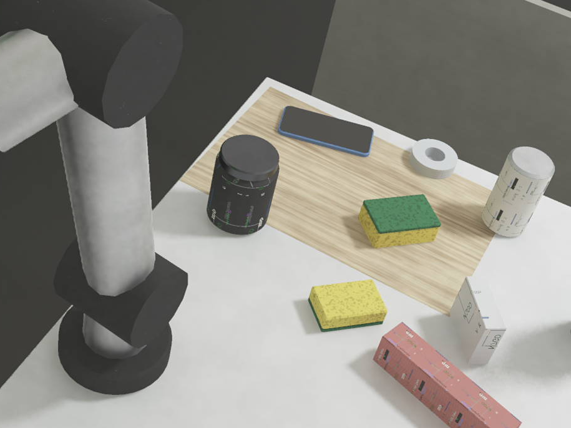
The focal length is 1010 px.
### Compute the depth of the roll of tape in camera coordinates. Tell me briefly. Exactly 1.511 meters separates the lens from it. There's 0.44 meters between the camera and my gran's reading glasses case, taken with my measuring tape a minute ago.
Depth: 1.511 meters.

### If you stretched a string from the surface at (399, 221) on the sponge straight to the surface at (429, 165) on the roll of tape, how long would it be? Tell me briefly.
I get 0.162 meters.

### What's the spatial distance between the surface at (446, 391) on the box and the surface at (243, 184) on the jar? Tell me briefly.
Straight line: 0.364 meters.

